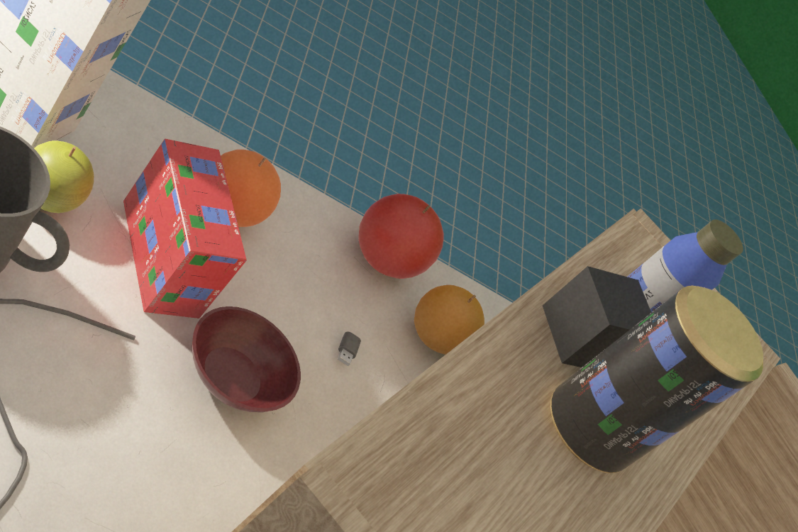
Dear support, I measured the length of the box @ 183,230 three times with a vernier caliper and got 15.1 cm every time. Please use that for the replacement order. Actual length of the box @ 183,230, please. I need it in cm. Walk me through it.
Actual span = 15.1 cm (from the question)
Answer: 15.1 cm
